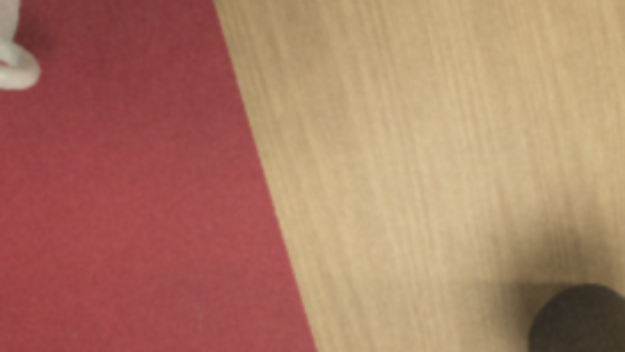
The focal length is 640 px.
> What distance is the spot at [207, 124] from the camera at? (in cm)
approximately 30.1 cm
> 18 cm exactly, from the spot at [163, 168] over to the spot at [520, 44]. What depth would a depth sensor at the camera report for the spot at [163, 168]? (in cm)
approximately 30.6 cm
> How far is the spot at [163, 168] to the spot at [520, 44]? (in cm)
18 cm
